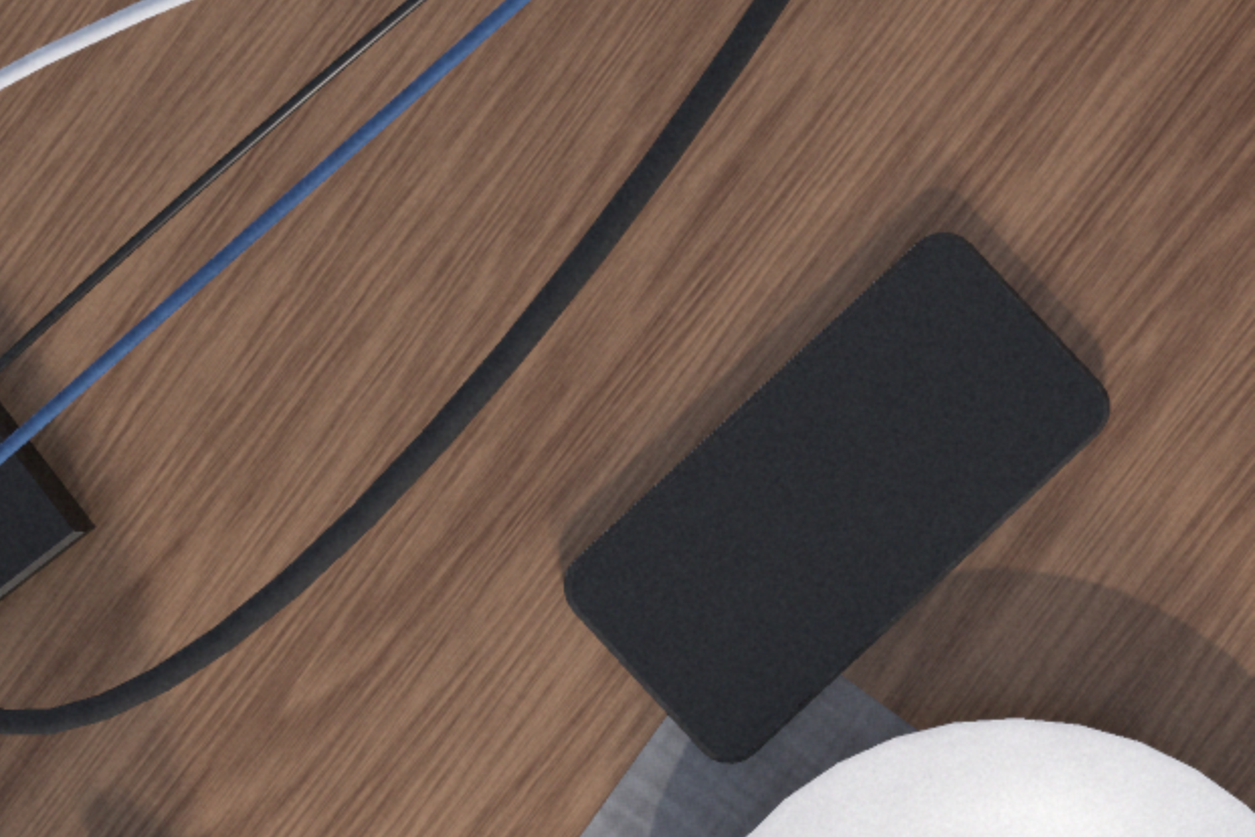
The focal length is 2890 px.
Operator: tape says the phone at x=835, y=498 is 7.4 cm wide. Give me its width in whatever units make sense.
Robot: 7.4 cm.
